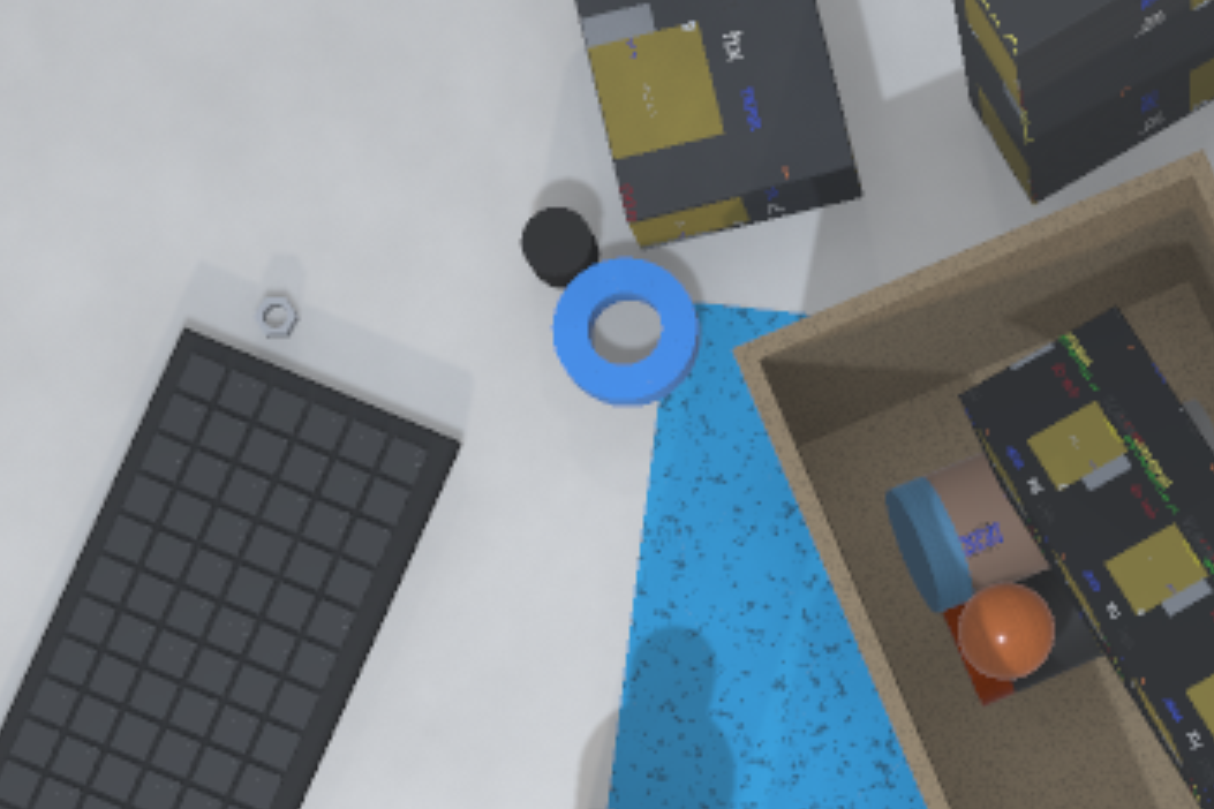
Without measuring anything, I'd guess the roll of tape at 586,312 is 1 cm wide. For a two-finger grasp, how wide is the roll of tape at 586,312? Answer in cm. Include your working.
Distance ≈ 212.6 cm
Endpoints: (574, 280), (676, 382)
Size in pixels = √((676 − 574)² + (382 − 280)²) = 144 px
Focal length ≈ 4940 px
Real size = distance × size in pixels ÷ focal length = 212.6 × 144 ÷ 4940 = 6.2 cm
